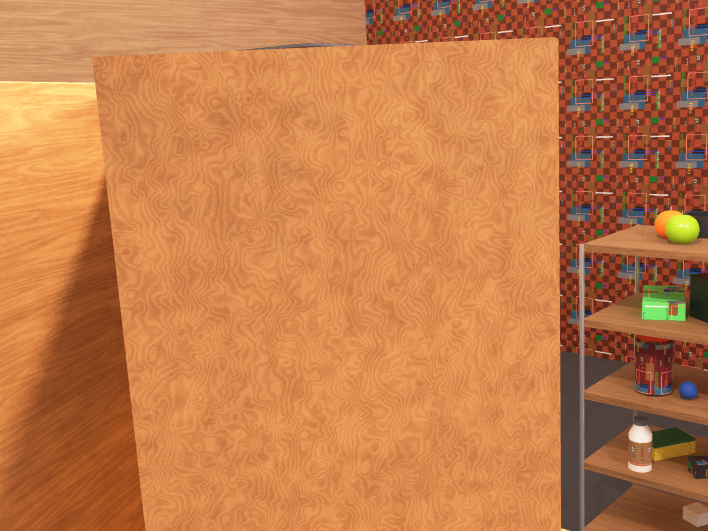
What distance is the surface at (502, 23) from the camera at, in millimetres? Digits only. 3836
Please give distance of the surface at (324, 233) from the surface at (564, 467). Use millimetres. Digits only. 2464
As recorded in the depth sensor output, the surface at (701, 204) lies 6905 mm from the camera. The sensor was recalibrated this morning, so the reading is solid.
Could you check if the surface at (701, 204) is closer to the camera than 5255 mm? no
